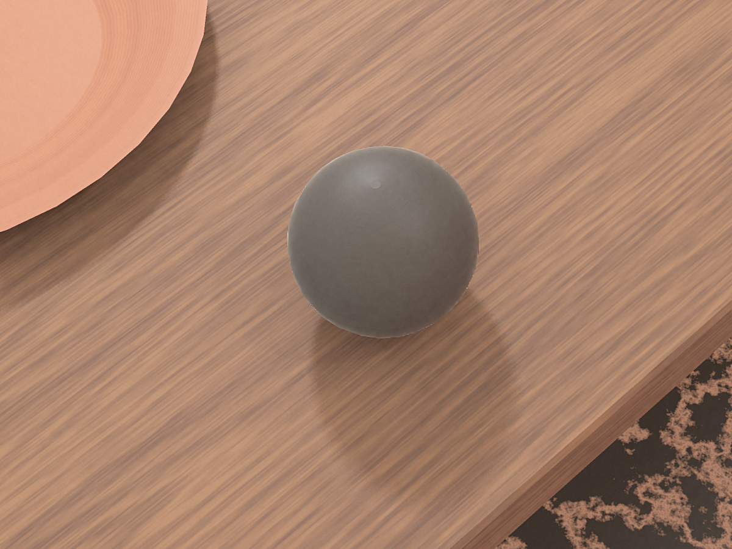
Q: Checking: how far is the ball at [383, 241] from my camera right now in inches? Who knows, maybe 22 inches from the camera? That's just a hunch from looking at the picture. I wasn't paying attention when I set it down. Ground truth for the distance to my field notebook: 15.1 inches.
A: It's roughly 16.6 inches from the lens.
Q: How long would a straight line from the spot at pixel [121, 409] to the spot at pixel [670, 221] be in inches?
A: I get 8.4 inches.
